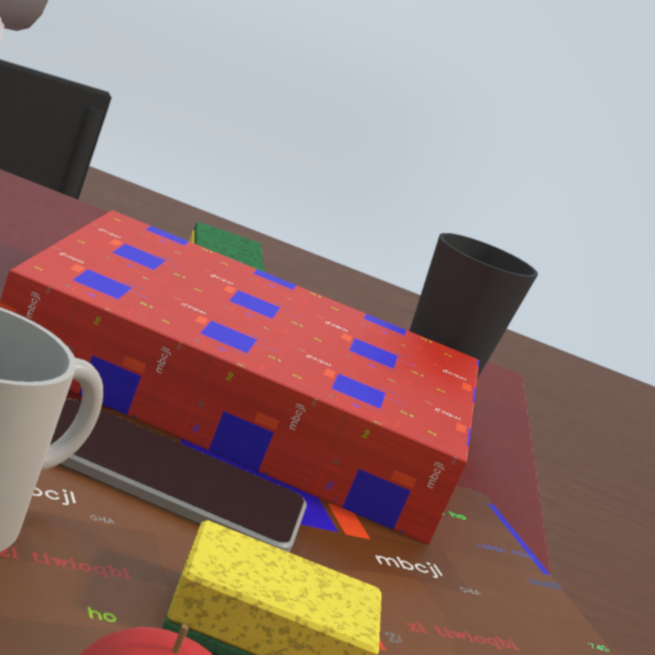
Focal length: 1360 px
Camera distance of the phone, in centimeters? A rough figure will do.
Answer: 71 cm.
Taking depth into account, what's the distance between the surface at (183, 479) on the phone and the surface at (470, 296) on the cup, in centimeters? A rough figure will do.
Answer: 32 cm.
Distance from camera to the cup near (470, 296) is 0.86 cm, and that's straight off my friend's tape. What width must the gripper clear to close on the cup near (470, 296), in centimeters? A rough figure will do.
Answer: 7 cm.
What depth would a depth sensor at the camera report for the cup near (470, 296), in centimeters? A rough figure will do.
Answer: About 94 cm, going by the photo. Is 0.86 cm a typo?
